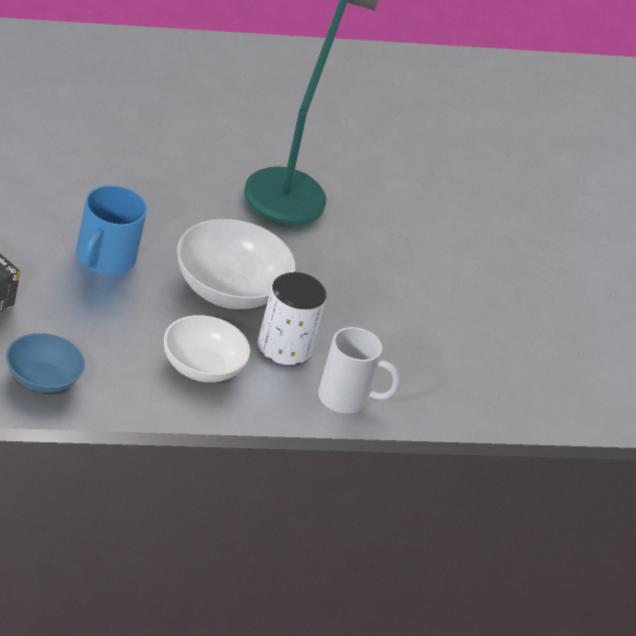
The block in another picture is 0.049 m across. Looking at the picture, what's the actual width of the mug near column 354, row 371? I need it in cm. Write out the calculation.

Distance from the camera ≈ 399.5 cm
Edge pixels: (326, 363), (399, 384)
Span in the image = √((399 − 326)² + (384 − 363)²) = 76 px
Focal length ≈ 3020 px
Physical span = distance from the camera × span in the image / focal length = 399.5 × 76 / 3020 = 10.1 cm
